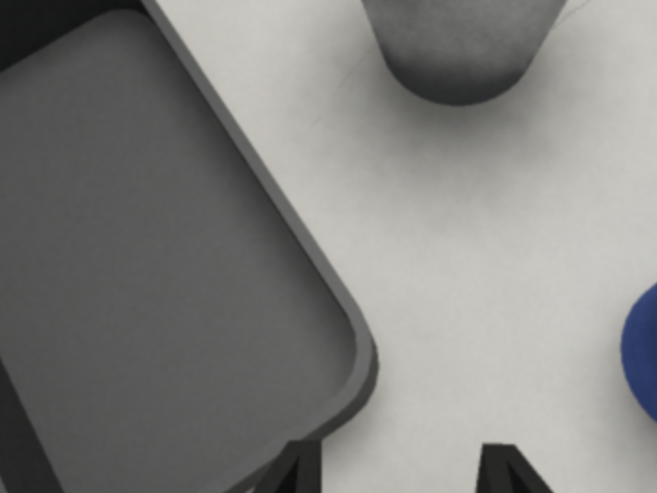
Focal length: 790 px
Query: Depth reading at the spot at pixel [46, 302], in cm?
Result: 24.3 cm
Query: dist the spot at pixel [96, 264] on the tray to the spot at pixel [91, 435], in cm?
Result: 4.9 cm
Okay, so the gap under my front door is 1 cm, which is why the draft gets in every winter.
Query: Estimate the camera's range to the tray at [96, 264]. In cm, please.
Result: 24.4 cm
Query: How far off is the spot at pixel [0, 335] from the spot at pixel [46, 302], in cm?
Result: 1.6 cm
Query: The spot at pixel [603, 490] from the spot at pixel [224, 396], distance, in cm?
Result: 10.6 cm
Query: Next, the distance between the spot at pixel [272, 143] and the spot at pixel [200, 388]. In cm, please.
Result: 7.8 cm
